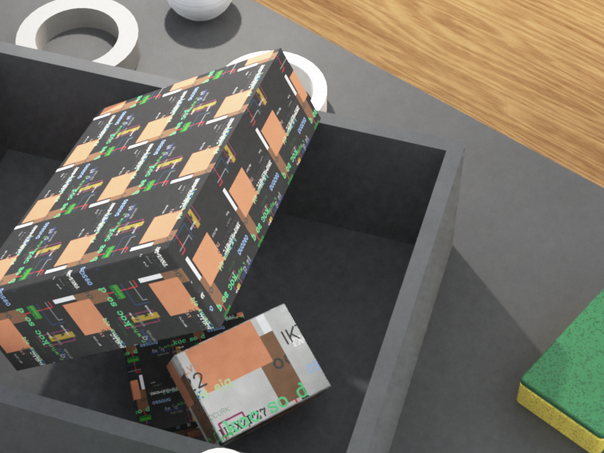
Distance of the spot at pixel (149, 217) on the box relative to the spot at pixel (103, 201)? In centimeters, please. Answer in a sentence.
A straight line from the spot at pixel (149, 217) on the box to the spot at pixel (103, 201) would be 6.8 centimetres long.
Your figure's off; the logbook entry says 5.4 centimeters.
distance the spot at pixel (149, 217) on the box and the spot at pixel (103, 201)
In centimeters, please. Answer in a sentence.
The direct distance between the spot at pixel (149, 217) on the box and the spot at pixel (103, 201) works out to 5.4 centimetres.
